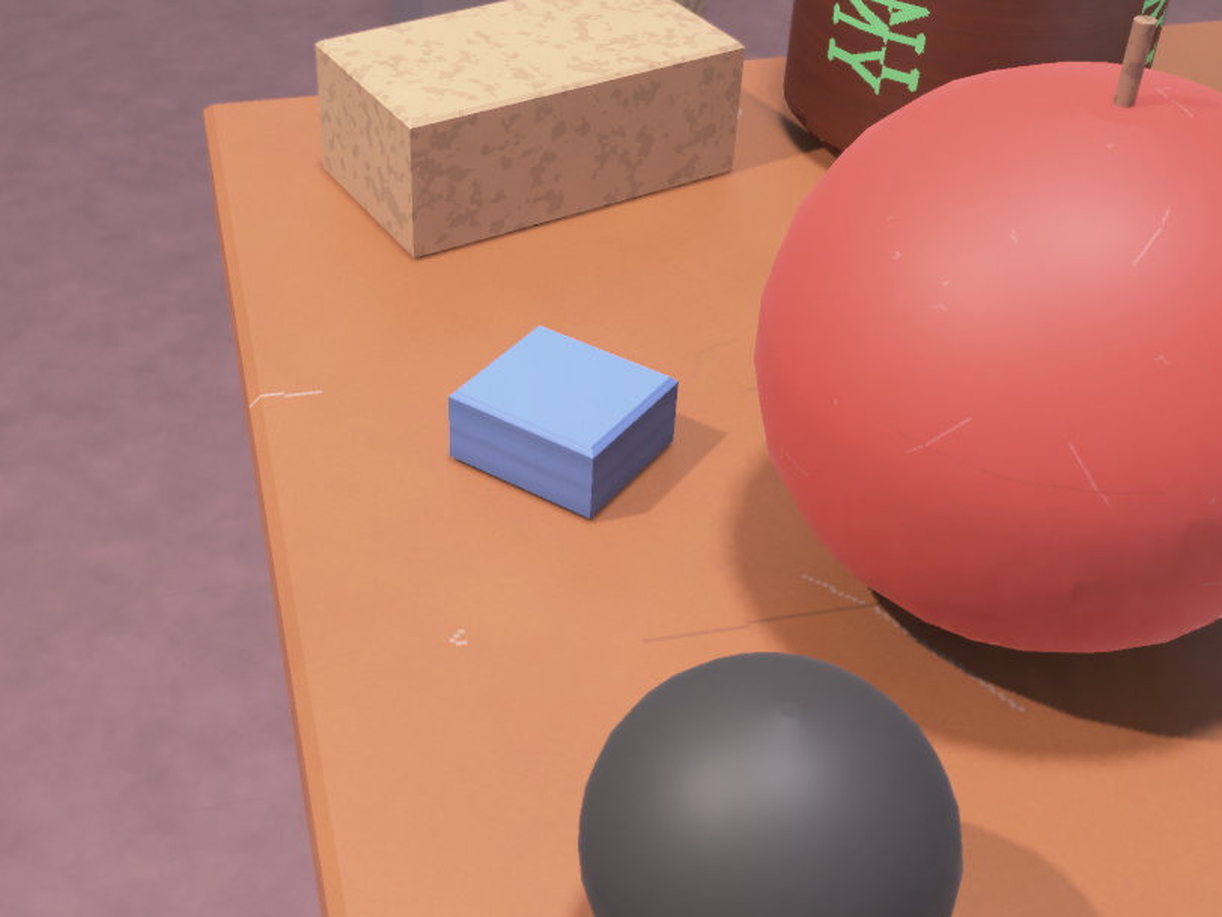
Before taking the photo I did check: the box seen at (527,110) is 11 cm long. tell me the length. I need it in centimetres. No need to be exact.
11
